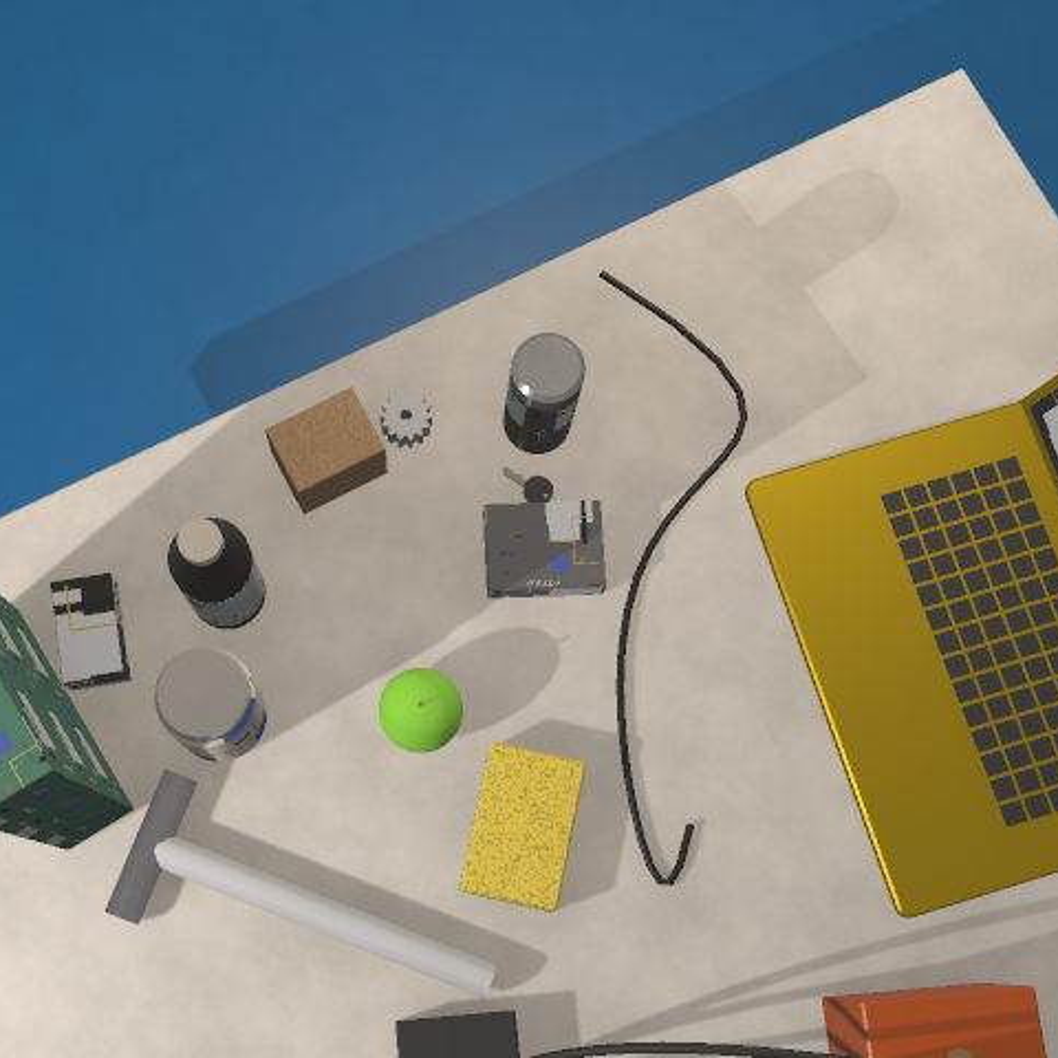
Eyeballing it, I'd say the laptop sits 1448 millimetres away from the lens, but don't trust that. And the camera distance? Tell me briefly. The camera is 1248 millimetres from the laptop.
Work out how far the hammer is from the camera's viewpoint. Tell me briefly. I'd say 1195 millimetres.
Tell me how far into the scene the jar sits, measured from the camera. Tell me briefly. About 1138 millimetres.
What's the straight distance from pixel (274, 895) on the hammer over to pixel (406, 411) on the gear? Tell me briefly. My estimate is 381 millimetres.
